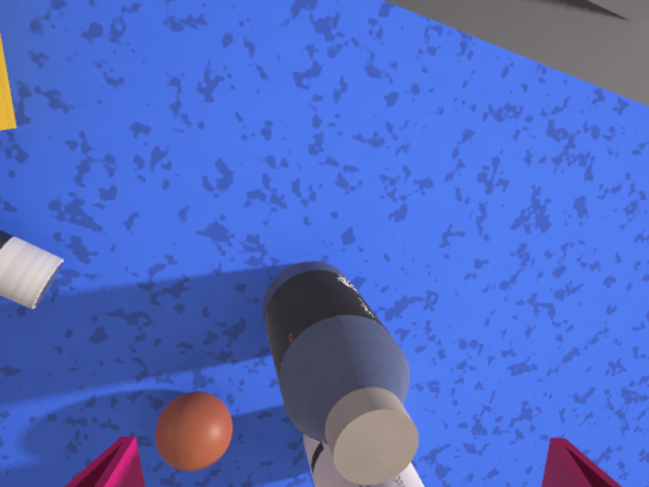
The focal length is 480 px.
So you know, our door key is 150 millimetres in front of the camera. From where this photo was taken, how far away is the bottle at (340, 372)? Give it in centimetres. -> 17.5 centimetres
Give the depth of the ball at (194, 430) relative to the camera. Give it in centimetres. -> 23.7 centimetres
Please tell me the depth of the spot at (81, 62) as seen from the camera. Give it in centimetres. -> 21.4 centimetres
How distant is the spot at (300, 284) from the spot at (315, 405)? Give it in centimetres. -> 7.3 centimetres
